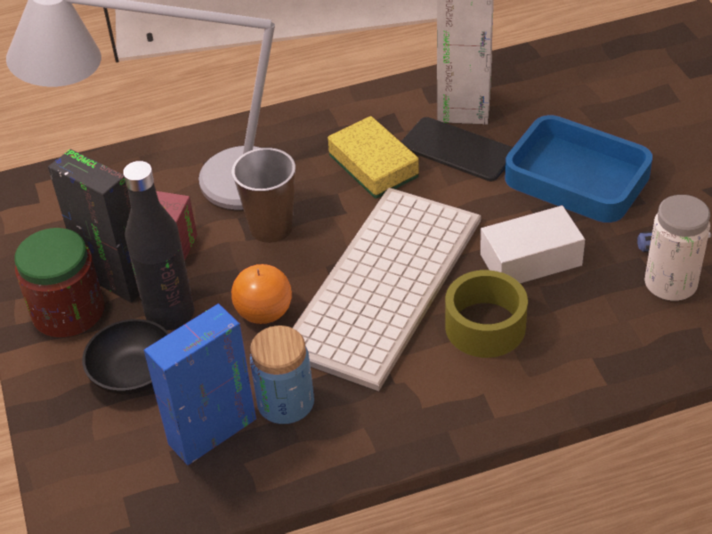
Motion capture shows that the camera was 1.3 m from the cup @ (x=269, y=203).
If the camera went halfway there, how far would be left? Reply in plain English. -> It works out to 0.65 m.
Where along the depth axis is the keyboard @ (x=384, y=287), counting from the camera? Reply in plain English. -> The scene depth at the keyboard @ (x=384, y=287) is 1.28 m.
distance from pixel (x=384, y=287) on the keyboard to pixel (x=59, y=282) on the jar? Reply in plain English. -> The distance from pixel (x=384, y=287) on the keyboard to pixel (x=59, y=282) on the jar is 0.32 m.
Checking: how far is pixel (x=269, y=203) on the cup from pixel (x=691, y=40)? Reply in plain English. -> In the real scene, pixel (x=269, y=203) on the cup and pixel (x=691, y=40) are separated by 0.59 m, point to point.
